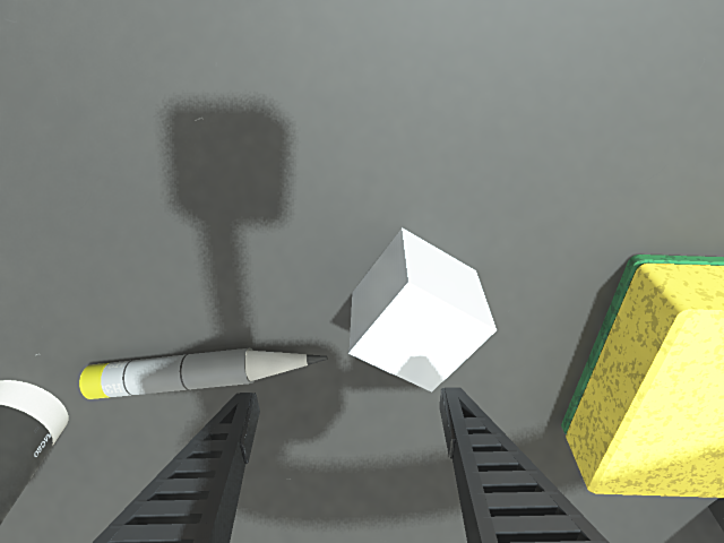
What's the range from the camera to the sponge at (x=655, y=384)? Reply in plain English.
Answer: The scene depth at the sponge at (x=655, y=384) is 17.6 cm.
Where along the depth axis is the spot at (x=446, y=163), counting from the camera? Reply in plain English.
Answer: The distance between the lens and the spot at (x=446, y=163) is 17 cm.
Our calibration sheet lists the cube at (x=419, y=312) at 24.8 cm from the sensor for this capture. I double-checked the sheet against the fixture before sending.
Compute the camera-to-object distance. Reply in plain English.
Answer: The camera is separated from the cube at (x=419, y=312) by 24.8 cm.
